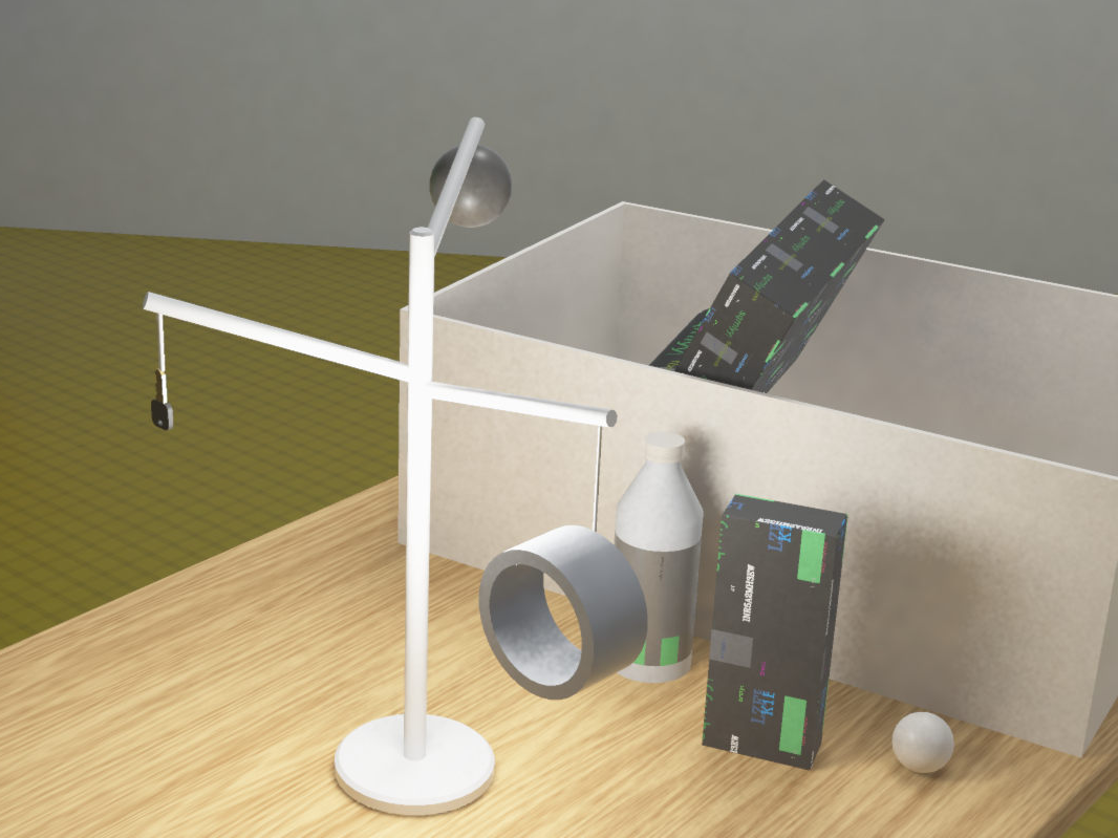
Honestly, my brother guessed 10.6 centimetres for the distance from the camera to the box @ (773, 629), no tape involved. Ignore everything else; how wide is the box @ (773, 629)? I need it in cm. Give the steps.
Depth ≈ 127.5 cm
Endpoints: (712, 625), (833, 639)
Span in the image = √((833 - 712)² + (639 - 625)²) = 122 px
Focal length ≈ 1830 px
Physical span = depth × span in the image / focal length = 127.5 × 122 / 1830 = 8.5 cm
